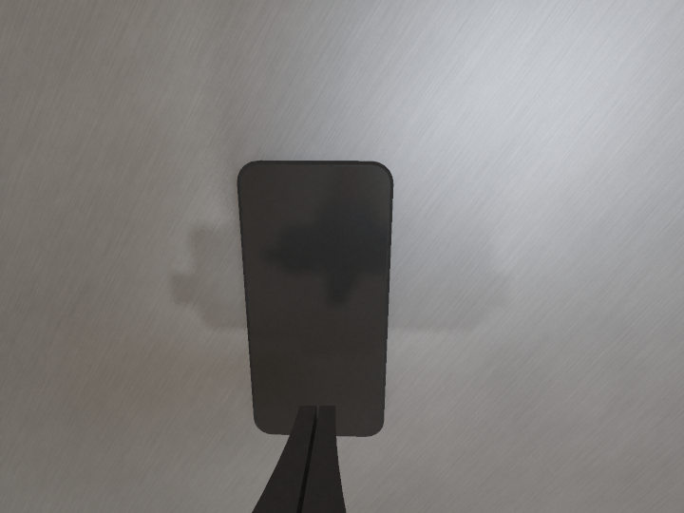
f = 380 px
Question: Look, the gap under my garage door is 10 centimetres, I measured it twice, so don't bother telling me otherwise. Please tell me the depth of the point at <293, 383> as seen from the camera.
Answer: In camera coordinates, the point at <293, 383> has a depth of 19.2 centimetres.

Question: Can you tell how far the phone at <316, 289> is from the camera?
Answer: Seen from the camera, the phone at <316, 289> lies at a depth of 17.8 centimetres.

